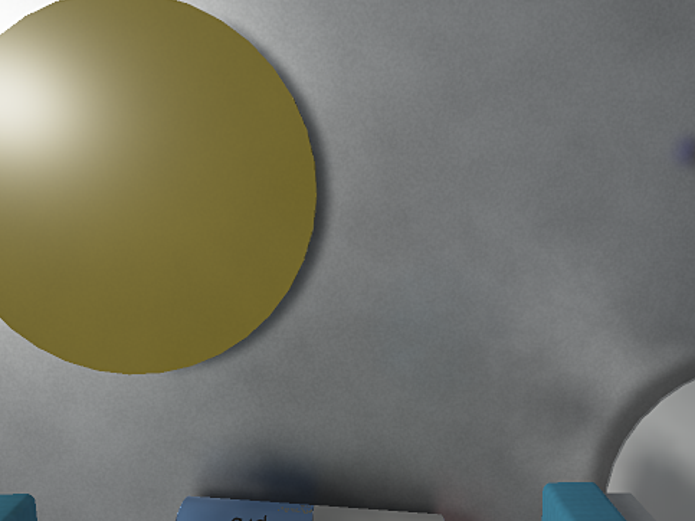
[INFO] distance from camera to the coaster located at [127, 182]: 0.12 metres
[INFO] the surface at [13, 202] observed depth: 0.12 metres
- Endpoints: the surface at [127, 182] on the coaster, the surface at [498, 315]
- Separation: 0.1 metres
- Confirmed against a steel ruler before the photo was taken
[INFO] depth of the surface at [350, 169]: 0.13 metres
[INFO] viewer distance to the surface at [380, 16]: 0.13 metres
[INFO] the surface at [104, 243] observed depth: 0.13 metres
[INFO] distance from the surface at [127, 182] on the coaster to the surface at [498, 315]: 0.1 metres
